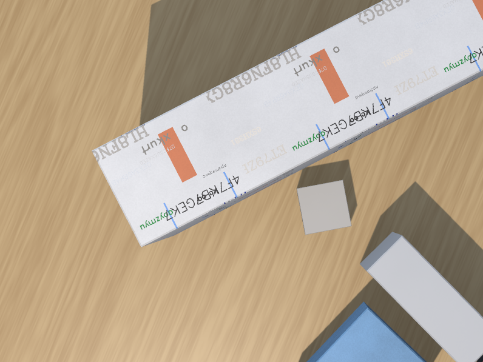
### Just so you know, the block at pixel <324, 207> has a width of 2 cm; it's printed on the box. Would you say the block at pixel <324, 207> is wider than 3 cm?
Nope.

